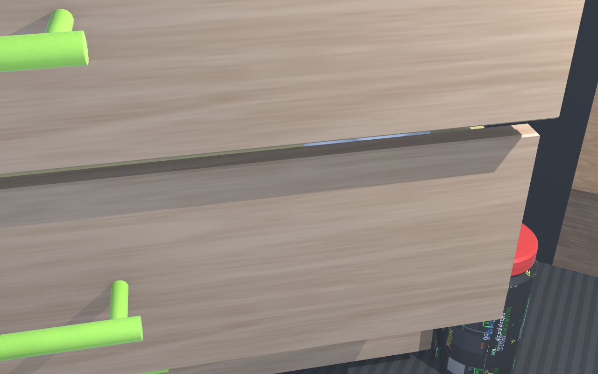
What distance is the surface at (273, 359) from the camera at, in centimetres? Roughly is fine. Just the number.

52

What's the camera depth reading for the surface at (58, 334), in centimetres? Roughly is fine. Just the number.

29

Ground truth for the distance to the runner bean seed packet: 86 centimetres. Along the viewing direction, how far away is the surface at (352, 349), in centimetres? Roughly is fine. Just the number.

53

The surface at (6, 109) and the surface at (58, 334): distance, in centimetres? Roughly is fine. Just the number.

10

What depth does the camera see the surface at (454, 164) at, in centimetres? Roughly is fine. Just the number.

32

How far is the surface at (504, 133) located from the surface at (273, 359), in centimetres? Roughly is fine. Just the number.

28

